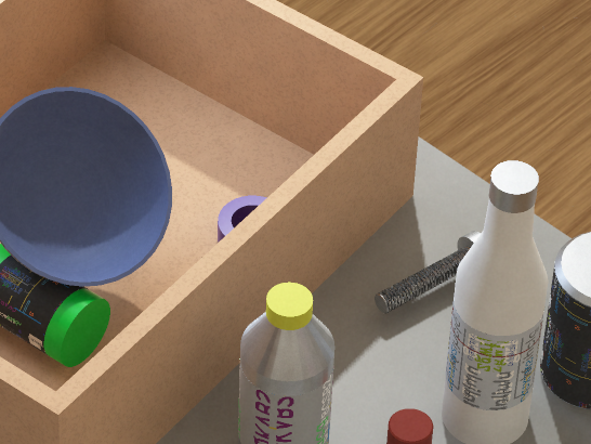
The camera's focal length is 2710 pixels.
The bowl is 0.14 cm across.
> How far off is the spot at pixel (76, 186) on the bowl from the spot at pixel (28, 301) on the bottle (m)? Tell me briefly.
Just about 0.1m.
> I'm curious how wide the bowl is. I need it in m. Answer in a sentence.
About 0.14m, going by the photo. Is 0.14 cm a typo?
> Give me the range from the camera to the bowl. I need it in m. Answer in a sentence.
I'd estimate 1.92m.
